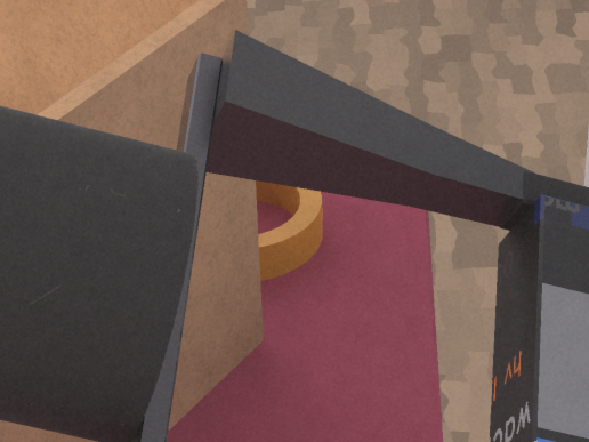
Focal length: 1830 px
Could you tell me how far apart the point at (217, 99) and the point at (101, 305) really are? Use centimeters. About 7.8 cm
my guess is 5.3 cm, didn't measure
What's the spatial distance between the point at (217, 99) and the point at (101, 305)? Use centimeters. About 7.8 cm
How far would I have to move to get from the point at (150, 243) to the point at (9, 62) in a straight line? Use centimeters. About 65.4 cm
